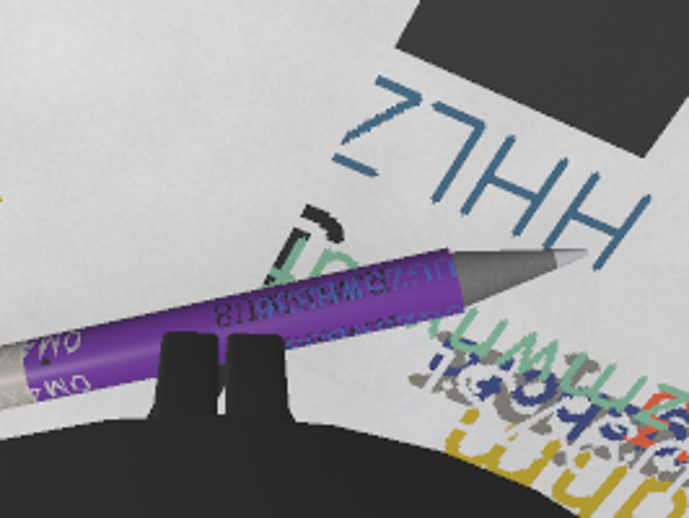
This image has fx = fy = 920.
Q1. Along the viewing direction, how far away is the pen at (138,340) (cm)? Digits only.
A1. 13.2

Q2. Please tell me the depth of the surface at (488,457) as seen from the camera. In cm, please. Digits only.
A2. 16

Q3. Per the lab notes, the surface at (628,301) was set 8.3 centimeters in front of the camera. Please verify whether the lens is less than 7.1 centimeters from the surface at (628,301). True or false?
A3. False

